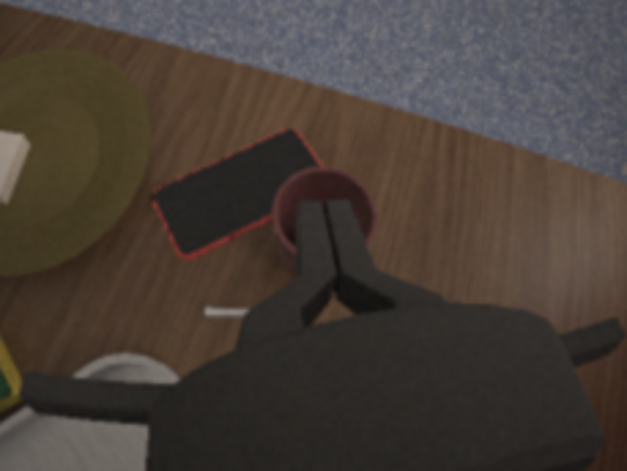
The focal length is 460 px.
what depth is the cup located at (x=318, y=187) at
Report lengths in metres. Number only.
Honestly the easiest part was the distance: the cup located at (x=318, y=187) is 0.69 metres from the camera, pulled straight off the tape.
0.69
